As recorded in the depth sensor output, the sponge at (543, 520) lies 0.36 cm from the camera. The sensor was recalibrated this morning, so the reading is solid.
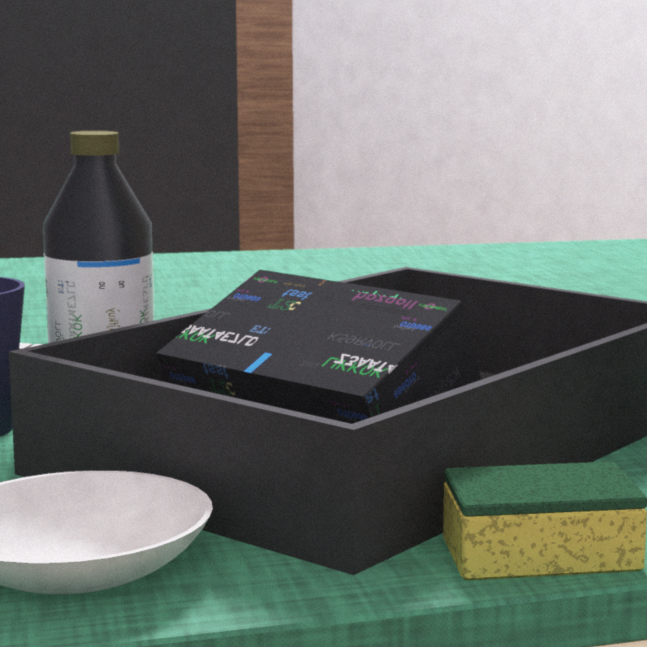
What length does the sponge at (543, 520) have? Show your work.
0.36 cm can't be right, so I'll go by the picture.
Distance ≈ 73.4 cm
Edge pixels: (443, 524), (646, 516)
Size in pixels = sqrt((646 - 443)^2 + (524 - 516)^2) = 203 px
Focal length ≈ 1450 px
True size = distance * size in pixels / focal length = 73.4 * 203 / 1450 = 10.3 cm
